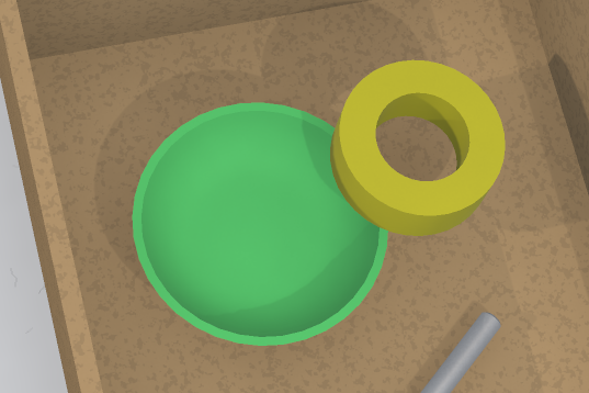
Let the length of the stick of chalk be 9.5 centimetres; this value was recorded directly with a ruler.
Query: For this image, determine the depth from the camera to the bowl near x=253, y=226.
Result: around 62.6 centimetres
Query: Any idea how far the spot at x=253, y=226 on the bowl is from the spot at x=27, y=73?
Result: around 10.5 centimetres
